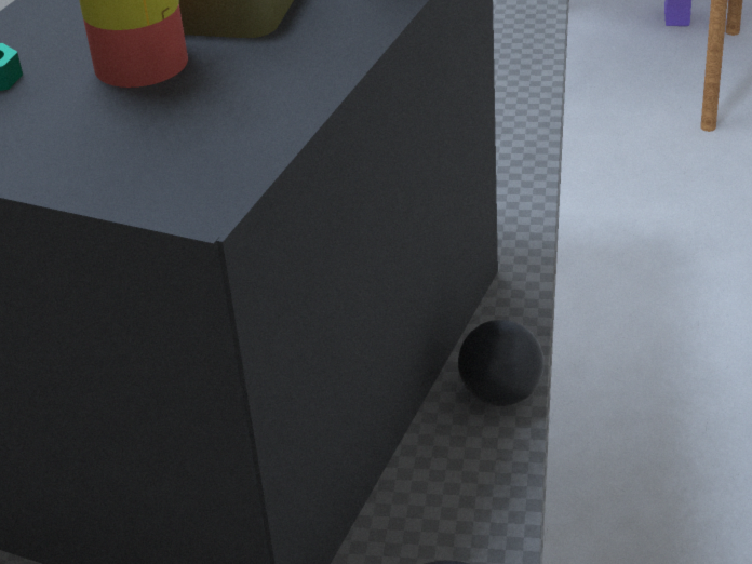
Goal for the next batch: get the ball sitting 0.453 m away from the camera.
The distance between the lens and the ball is 1.026 m.
